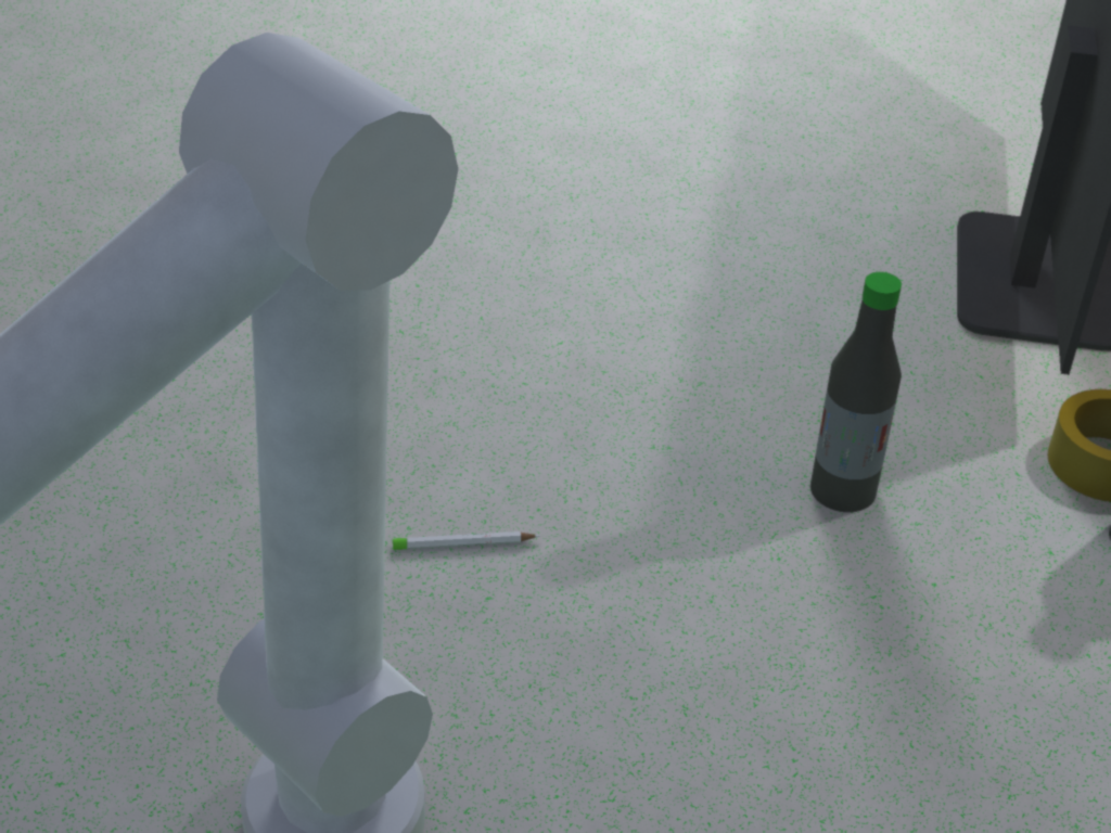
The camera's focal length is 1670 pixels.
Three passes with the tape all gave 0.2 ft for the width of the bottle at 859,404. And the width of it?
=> 0.2 ft
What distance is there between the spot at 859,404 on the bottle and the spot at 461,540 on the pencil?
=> ~1.2 ft
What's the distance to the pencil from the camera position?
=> ~4.9 ft
